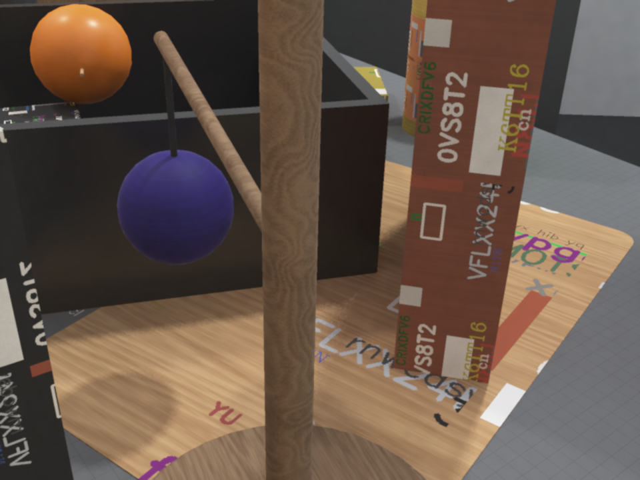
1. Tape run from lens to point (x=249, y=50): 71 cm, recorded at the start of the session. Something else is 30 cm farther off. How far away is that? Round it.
101 cm
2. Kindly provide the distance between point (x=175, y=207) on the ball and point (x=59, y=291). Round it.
15 cm
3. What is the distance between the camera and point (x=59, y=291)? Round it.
46 cm
